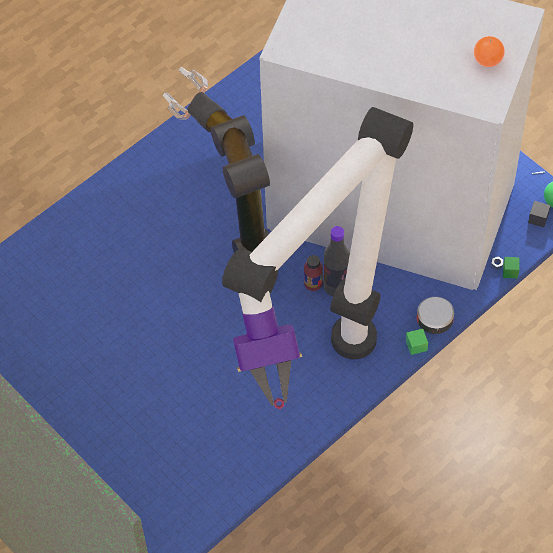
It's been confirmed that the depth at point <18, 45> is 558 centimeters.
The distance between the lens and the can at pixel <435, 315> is 389 centimeters.
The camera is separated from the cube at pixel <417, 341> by 385 centimeters.
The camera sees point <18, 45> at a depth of 558 centimeters.
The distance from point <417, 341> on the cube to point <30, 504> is 98 centimeters.
